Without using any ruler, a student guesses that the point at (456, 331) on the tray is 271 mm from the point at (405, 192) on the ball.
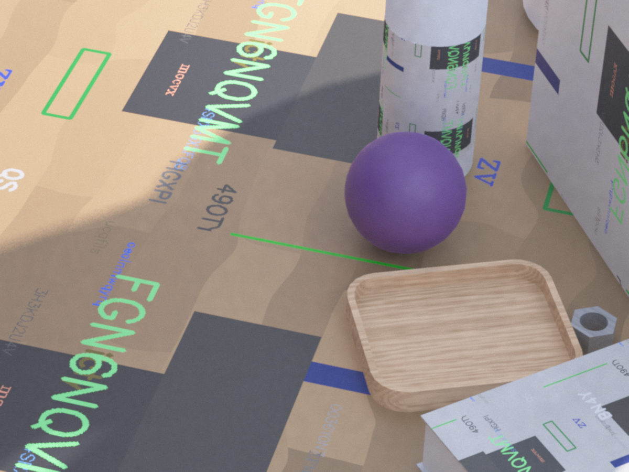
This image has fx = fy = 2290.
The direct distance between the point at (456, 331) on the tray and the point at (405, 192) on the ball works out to 67 mm.
